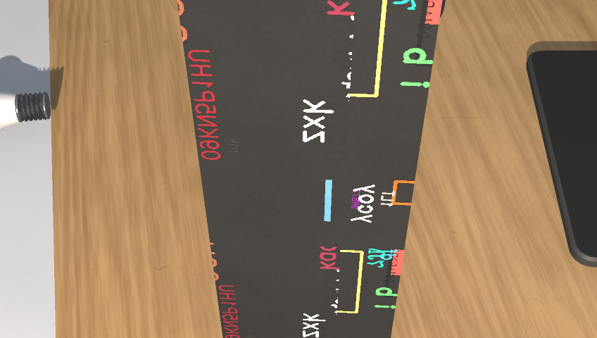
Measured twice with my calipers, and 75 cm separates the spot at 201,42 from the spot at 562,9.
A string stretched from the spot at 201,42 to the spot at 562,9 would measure 75 cm.
